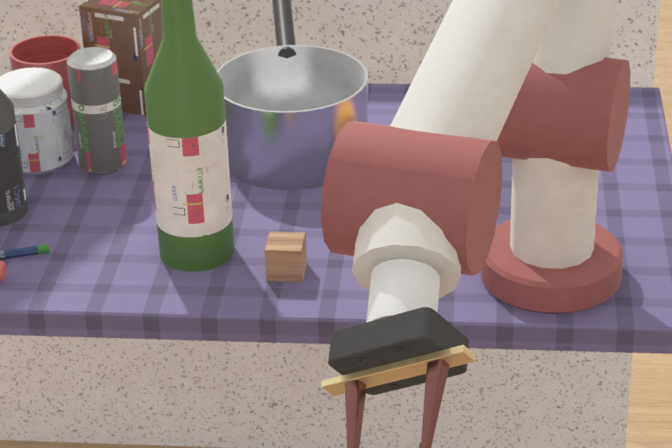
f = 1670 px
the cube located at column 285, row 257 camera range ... 162 cm
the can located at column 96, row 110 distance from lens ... 179 cm
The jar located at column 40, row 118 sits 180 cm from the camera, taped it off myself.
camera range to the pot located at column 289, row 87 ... 191 cm
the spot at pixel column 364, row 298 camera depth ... 161 cm
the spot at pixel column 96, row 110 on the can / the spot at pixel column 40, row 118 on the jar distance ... 6 cm
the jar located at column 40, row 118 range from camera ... 180 cm
